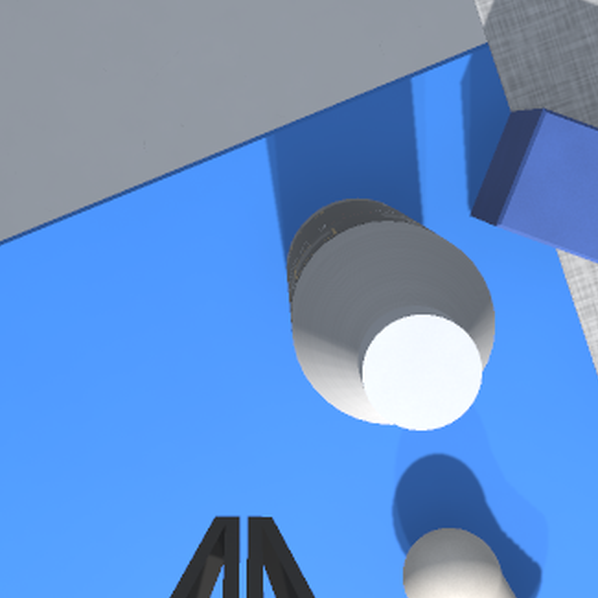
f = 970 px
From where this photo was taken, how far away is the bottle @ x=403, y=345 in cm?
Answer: It's roughly 25 centimetres from the lens.
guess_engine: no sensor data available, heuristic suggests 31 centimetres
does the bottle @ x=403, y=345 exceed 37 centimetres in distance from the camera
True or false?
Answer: false
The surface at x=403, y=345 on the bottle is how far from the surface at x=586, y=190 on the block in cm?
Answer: The distance is about 17 centimetres.
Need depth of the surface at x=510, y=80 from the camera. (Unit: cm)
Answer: Looks like 43 centimetres.
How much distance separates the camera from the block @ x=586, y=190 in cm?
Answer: It's roughly 39 centimetres from the lens.
